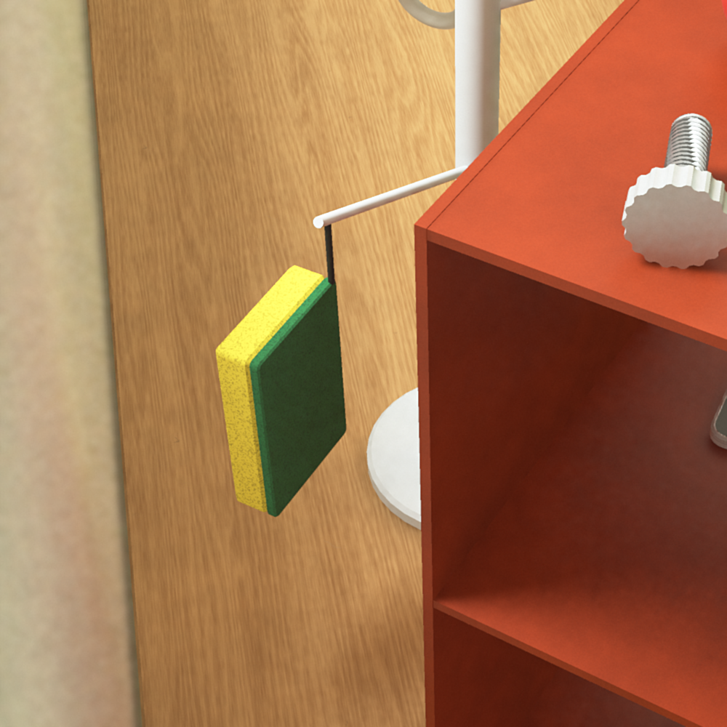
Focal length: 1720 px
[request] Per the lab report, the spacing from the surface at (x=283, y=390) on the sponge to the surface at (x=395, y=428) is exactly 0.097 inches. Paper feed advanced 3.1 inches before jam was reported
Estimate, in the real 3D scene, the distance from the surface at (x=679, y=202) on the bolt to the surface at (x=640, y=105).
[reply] 4.2 inches
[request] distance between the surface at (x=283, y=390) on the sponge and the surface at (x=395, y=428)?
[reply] It looks closer to 12.2 inches, so I'd double-check that 0.097 inches.
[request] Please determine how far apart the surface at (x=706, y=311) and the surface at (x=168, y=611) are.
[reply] 22.3 inches
